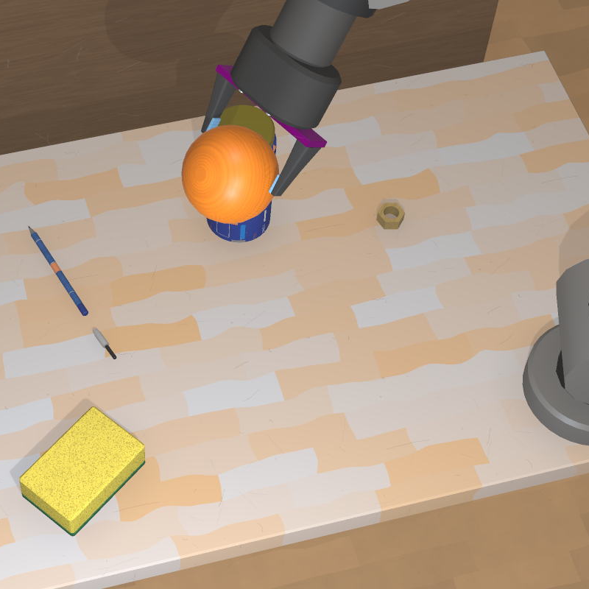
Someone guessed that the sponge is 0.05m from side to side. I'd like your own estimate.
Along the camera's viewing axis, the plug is 1.51m out.
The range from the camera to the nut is 1.61m.
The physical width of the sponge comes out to 0.07m.
